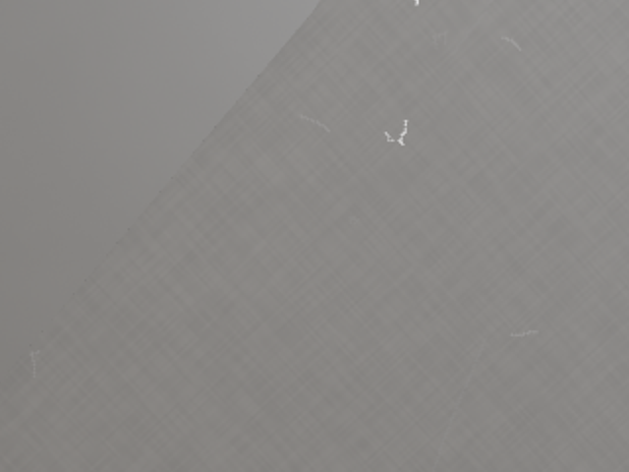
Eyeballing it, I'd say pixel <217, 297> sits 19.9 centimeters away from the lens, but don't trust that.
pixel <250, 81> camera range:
21.4 centimeters.
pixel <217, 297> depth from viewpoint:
21.8 centimeters.
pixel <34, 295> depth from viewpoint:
21 centimeters.
